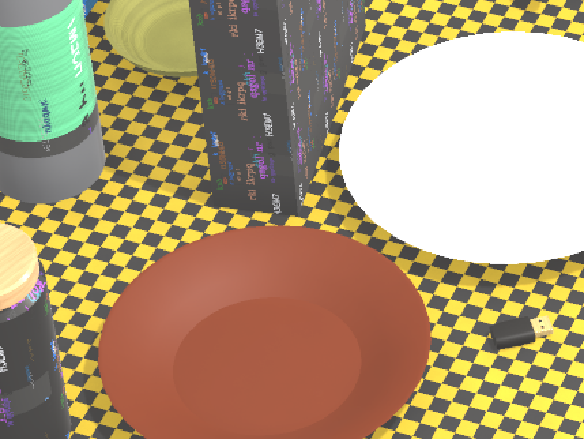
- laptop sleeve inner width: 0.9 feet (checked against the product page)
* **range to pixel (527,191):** 7 feet
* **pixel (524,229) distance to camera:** 6.9 feet
